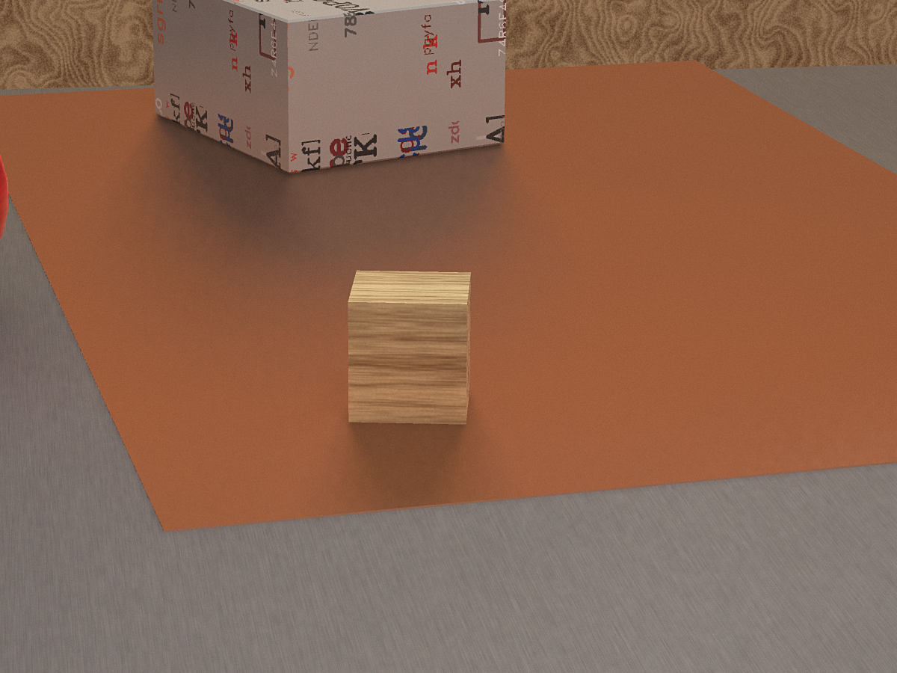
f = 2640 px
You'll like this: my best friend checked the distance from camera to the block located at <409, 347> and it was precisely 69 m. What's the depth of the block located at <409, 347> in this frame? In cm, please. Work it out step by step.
69 m can't be right, so I'll go by the picture.
Real size ≈ 3.2 cm
Edge pixels: (348, 346), (470, 348)
Size in pixels = sqrt((470 - 348)^2 + (348 - 346)^2) = 122 px
Depth = focal length * real size / size in pixels = 2640 * 3.2 / 122 = 69.2 cm
